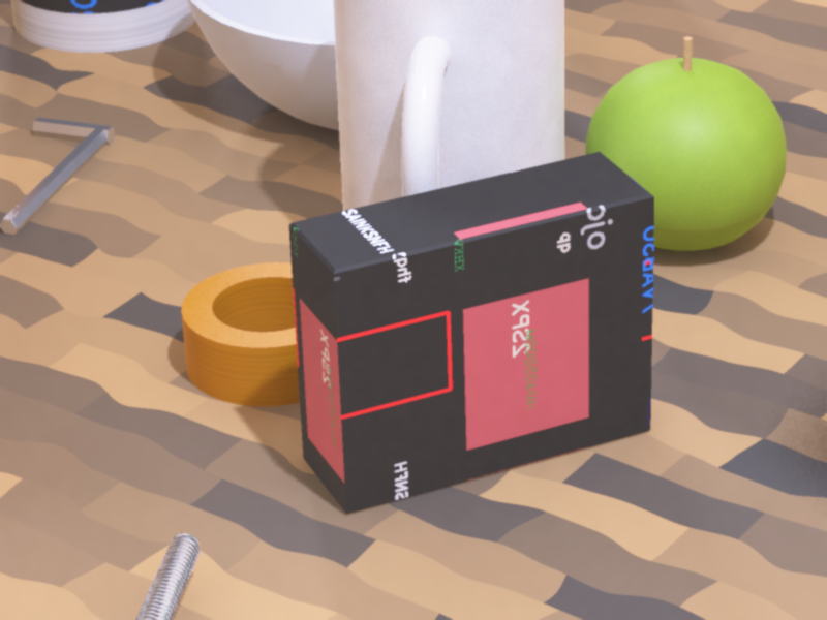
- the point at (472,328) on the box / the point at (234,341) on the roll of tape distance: 84 mm
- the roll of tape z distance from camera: 714 mm
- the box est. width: 95 mm
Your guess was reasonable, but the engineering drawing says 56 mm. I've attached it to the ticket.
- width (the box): 56 mm
